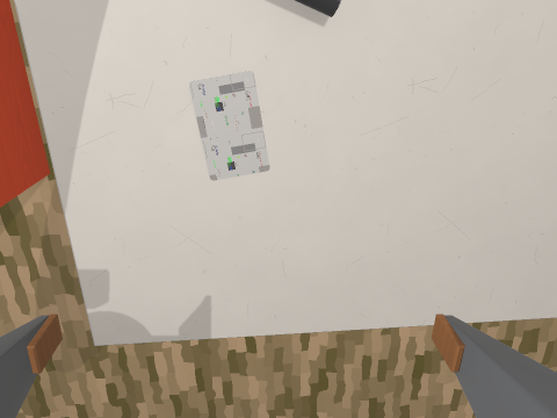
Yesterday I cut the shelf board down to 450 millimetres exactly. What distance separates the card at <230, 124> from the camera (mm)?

Approximately 356mm.

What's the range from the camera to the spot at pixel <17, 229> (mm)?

Around 1131mm.

